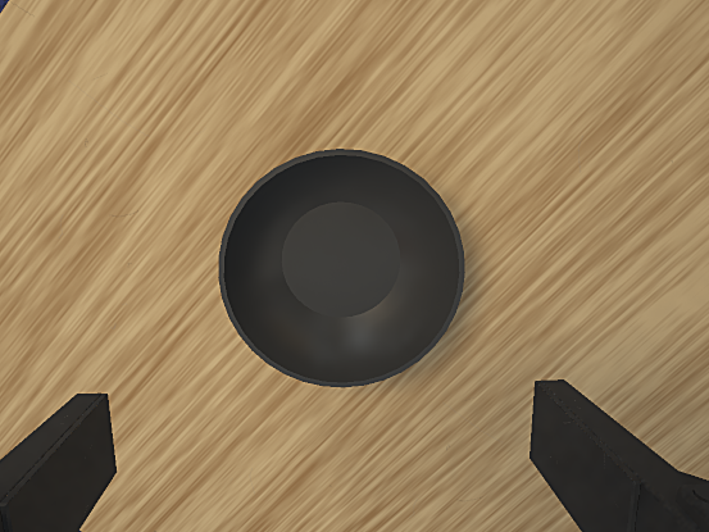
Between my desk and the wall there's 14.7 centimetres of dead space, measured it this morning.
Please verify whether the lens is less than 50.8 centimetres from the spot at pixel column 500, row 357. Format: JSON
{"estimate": true}
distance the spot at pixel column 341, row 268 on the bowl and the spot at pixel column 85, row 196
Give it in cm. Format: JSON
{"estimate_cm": 15.3}
